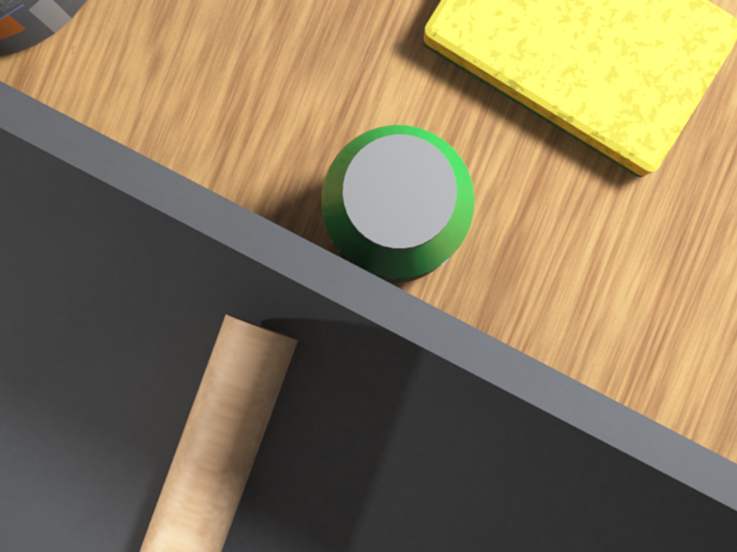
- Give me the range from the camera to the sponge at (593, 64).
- Roughly 0.558 metres.
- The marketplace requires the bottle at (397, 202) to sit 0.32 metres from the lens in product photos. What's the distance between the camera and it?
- That's 0.456 metres.
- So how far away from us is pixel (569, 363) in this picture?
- 0.583 metres.
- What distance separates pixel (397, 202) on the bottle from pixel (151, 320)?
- roughly 0.153 metres
